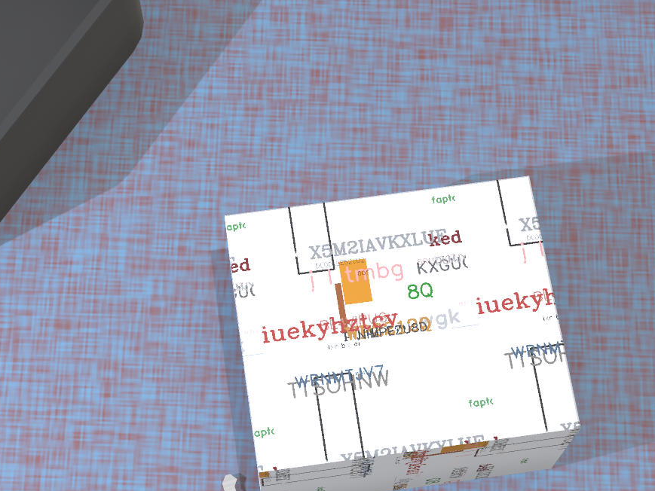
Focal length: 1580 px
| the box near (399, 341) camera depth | 633 millimeters |
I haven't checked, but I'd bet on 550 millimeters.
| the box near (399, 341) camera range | 633 millimeters |
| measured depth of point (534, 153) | 749 millimeters |
